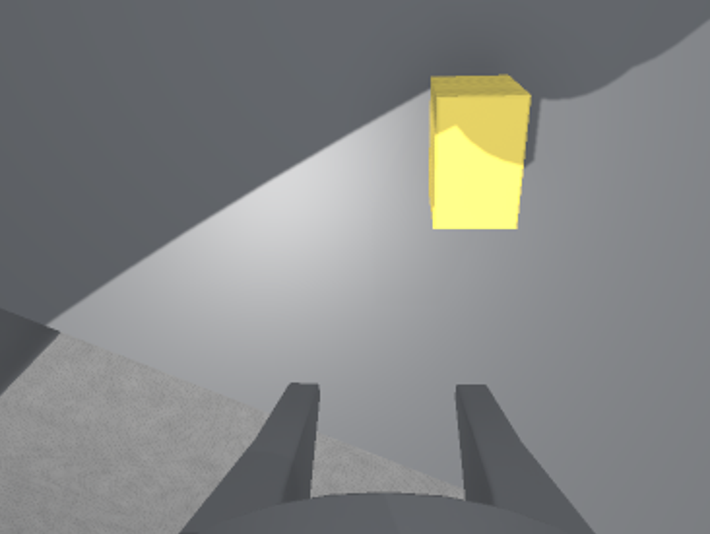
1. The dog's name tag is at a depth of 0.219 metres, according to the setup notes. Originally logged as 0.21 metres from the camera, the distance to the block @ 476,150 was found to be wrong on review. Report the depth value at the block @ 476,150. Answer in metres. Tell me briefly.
Seen from the camera, the block @ 476,150 lies at a depth of 0.188 metres.
